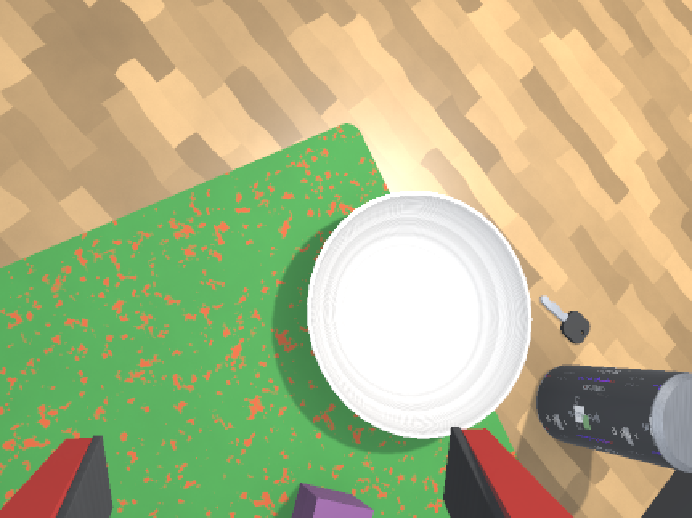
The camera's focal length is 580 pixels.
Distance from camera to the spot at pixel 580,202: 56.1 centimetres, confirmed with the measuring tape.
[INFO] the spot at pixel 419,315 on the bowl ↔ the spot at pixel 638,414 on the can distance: 16.6 centimetres
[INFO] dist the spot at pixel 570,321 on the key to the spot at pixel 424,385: 15.7 centimetres
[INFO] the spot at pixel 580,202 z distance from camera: 56.1 centimetres
